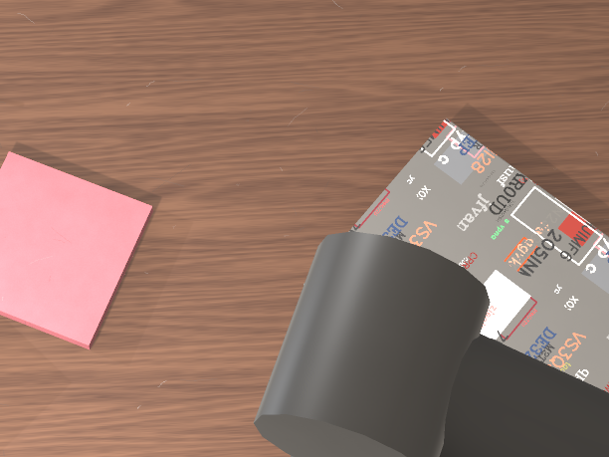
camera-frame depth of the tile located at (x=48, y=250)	140 cm.
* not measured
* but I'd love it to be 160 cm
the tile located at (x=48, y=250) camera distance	140 cm.
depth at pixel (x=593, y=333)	138 cm.
